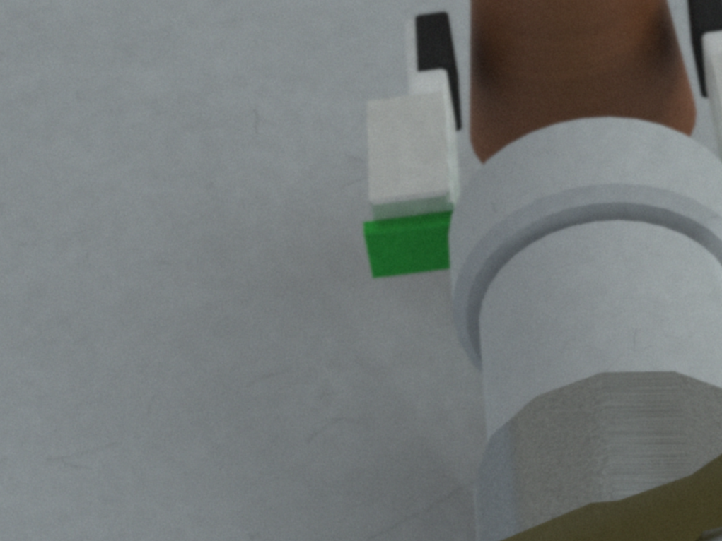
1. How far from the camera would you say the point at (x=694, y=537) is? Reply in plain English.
The depth is 0.512 m.
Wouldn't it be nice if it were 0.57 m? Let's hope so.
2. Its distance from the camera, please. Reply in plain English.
Somewhere near 0.512 m.
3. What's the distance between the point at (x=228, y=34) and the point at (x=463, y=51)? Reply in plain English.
That's roughly 0.088 m.
